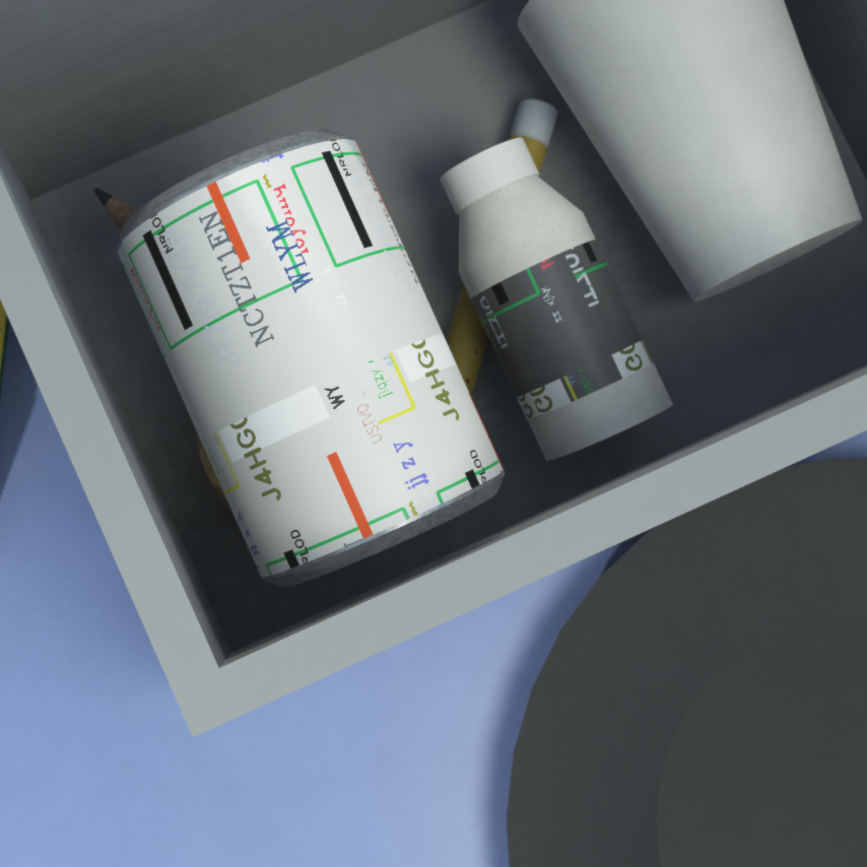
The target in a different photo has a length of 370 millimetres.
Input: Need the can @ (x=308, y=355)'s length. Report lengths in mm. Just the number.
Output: 109
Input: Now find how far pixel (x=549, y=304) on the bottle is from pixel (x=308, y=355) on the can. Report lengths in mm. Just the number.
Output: 122
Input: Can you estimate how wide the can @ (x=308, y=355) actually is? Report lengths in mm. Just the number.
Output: 72
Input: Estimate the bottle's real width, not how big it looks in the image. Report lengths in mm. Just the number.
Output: 44
